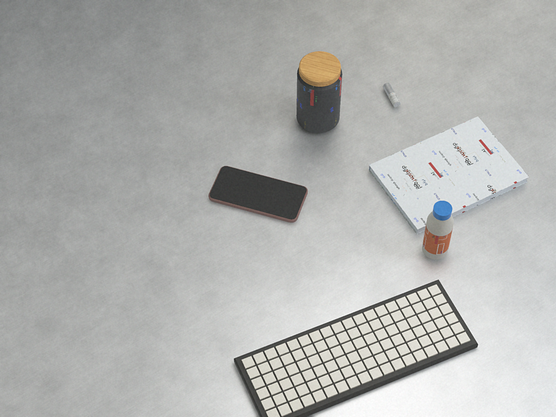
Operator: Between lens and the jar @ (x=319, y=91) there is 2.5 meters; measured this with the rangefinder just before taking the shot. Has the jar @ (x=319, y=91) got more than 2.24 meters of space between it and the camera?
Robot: yes
